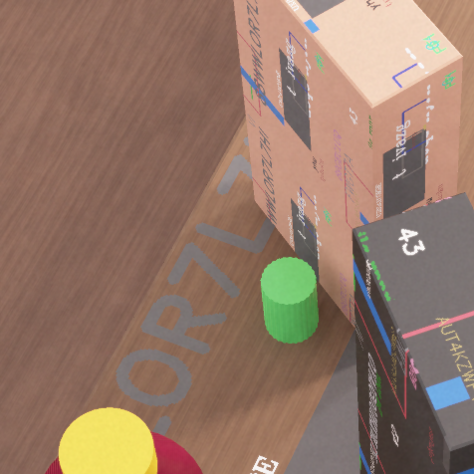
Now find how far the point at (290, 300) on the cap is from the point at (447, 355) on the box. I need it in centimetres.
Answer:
19.1
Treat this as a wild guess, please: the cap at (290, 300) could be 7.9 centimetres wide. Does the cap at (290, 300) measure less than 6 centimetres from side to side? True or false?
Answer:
true
